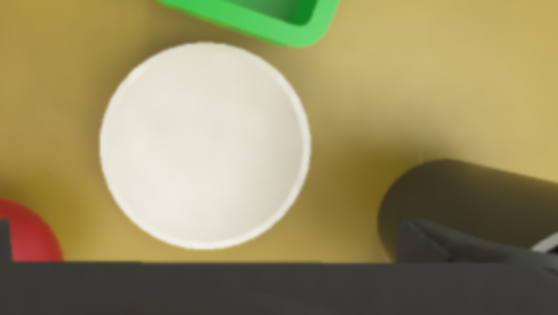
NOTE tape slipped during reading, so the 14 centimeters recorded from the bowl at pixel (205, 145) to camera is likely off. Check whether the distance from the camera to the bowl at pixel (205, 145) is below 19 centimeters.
no

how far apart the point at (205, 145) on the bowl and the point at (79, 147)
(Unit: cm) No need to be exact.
6

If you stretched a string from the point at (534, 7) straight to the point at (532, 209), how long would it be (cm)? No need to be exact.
12

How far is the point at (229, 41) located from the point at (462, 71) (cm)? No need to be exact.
10

